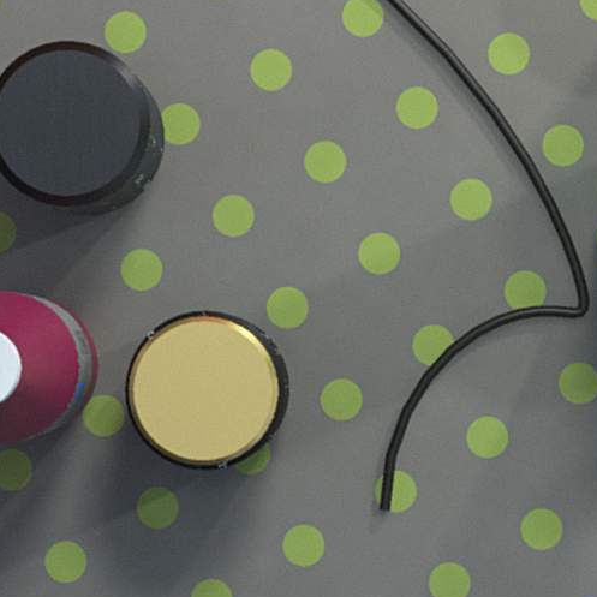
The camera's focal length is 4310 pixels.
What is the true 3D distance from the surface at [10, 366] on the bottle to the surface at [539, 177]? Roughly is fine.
0.3 meters
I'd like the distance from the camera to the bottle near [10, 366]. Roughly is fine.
1.6 meters
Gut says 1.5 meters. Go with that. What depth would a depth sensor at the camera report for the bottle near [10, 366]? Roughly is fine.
1.6 meters
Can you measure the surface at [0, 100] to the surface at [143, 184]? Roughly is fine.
0.1 meters
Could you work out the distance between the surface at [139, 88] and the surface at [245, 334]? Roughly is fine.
0.1 meters
